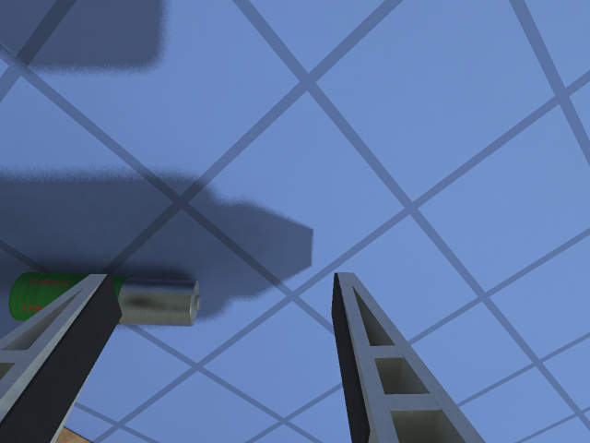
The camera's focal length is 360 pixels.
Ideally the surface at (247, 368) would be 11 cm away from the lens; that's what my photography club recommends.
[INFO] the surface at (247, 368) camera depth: 13.7 cm
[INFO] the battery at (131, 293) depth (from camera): 10.3 cm
